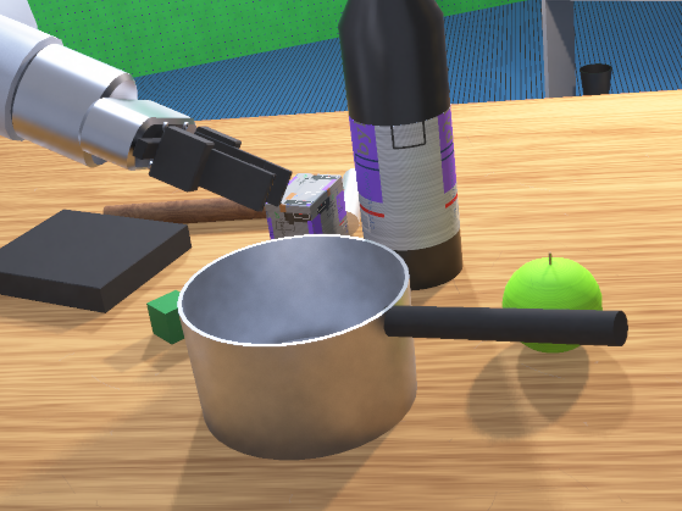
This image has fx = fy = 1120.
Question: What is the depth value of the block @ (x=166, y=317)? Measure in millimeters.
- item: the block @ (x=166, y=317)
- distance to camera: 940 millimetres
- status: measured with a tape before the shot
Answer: 940

